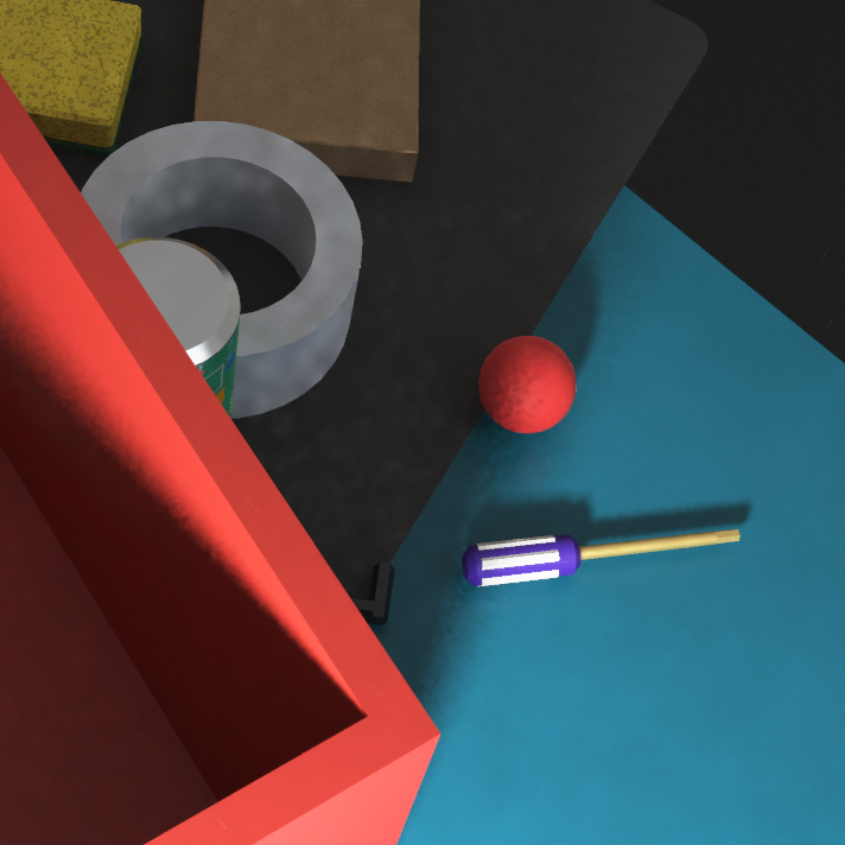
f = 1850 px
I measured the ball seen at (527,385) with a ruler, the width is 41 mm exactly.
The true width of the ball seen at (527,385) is 41 mm.
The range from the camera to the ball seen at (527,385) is 782 mm.
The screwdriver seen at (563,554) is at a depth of 771 mm.
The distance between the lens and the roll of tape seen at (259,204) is 819 mm.
